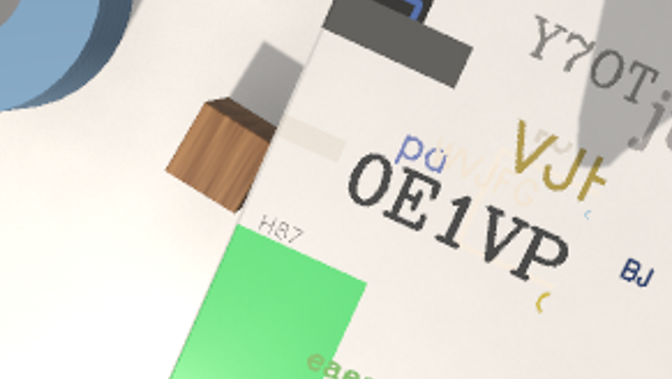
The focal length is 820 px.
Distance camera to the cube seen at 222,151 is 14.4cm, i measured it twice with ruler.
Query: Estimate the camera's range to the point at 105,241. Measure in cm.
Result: 16.6
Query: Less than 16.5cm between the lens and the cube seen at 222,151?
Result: Yes.
